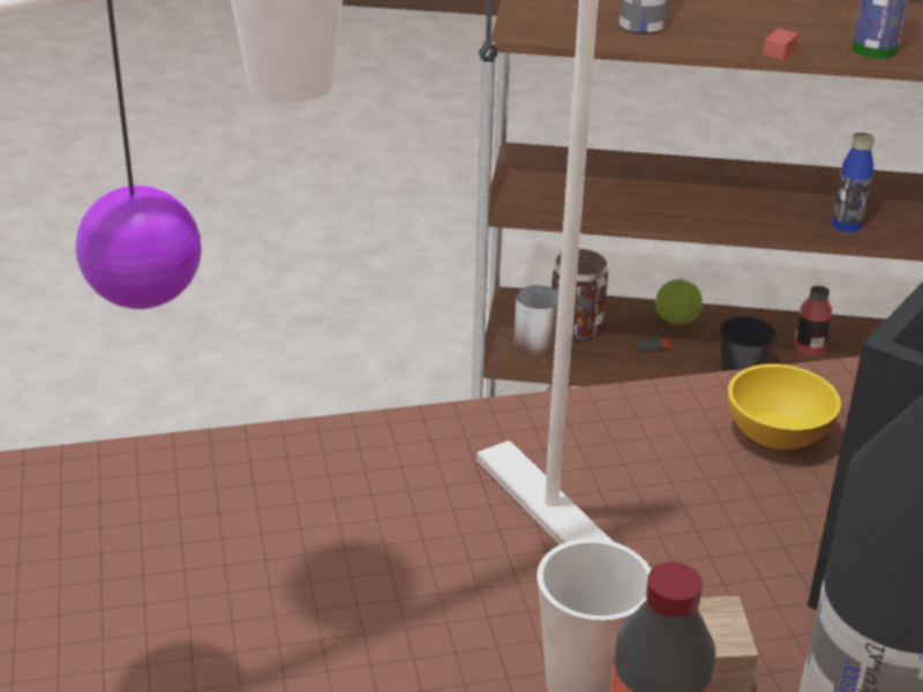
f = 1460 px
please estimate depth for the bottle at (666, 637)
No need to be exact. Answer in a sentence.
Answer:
Seen from the camera, the bottle at (666, 637) lies at a depth of 80 centimetres.
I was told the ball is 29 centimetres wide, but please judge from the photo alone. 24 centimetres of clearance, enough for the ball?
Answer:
yes
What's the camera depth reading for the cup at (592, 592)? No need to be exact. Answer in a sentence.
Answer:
Relative to the camera, the cup at (592, 592) sits at a depth of 94 centimetres.
